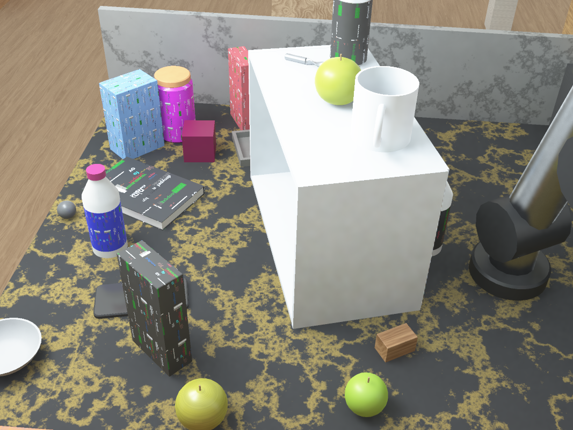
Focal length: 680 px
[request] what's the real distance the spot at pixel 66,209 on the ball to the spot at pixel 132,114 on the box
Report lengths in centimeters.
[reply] 25 cm
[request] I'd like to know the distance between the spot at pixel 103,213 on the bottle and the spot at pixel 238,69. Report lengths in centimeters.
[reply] 48 cm
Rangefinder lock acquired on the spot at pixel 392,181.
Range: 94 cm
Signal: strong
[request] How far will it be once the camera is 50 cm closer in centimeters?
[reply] 44 cm
